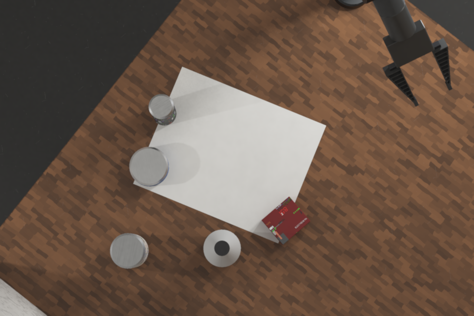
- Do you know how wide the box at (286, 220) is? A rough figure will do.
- roughly 8 centimeters
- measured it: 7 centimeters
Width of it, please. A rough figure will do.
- 7 centimeters wide.
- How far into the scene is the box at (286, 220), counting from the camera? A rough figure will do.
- That's 222 centimeters.
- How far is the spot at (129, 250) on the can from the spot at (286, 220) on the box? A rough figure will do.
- I get 31 centimeters.
